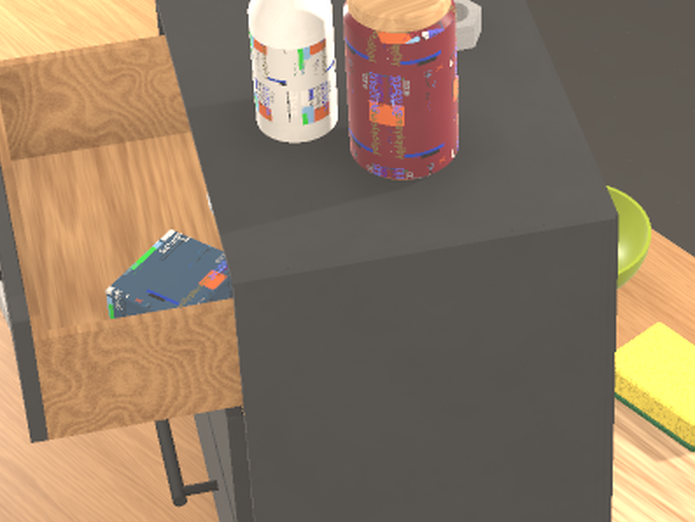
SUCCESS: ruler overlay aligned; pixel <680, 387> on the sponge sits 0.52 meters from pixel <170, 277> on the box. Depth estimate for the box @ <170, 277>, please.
Depth: 2.26 meters.
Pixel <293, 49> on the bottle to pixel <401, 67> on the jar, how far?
Straight line: 0.1 meters.
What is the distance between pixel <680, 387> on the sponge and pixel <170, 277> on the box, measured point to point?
0.52 meters
